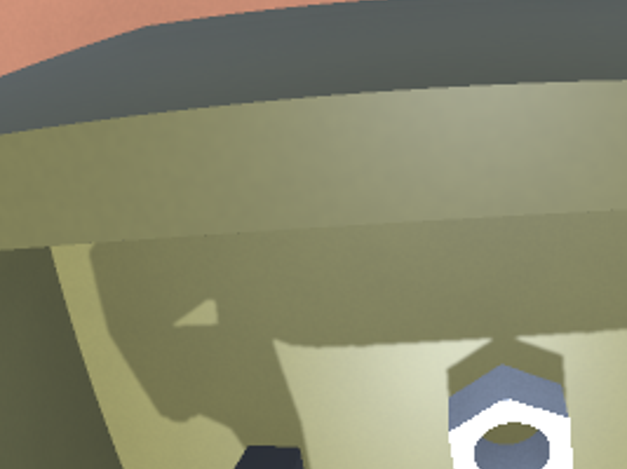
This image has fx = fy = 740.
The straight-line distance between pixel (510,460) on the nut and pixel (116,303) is 7.3 centimeters.
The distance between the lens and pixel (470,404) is 11.3 centimeters.
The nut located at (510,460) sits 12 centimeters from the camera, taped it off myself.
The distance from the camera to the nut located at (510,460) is 12 centimeters.
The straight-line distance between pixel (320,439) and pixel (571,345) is 4.8 centimeters.
